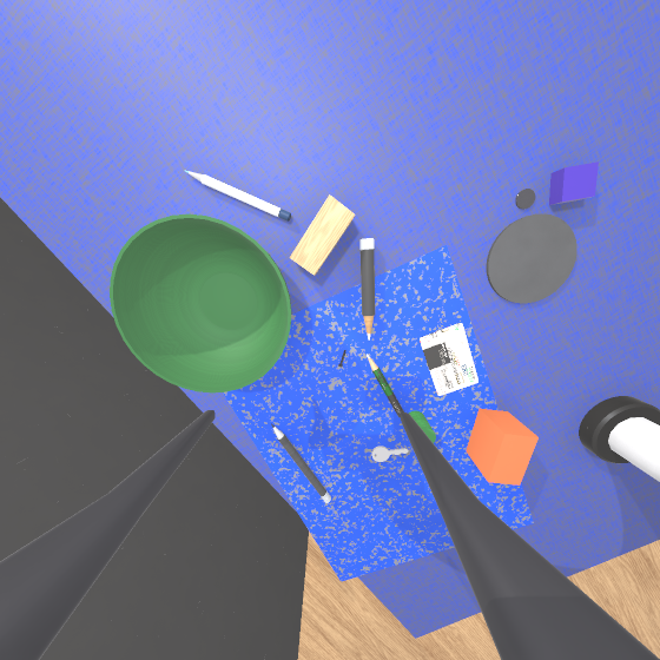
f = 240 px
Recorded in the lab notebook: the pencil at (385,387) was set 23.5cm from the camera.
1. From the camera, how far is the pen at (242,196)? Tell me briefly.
The camera is 19.4cm from the pen at (242,196).
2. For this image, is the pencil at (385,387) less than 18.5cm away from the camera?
No
